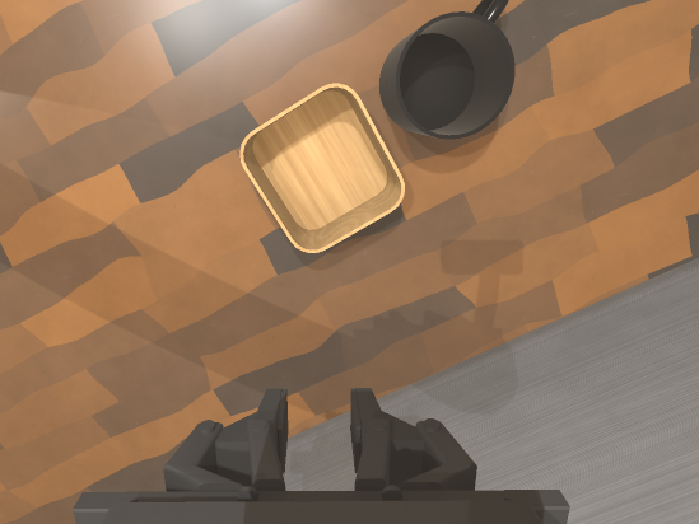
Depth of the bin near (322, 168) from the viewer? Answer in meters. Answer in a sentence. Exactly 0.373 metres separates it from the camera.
I'll go with the given 0.373 metres.
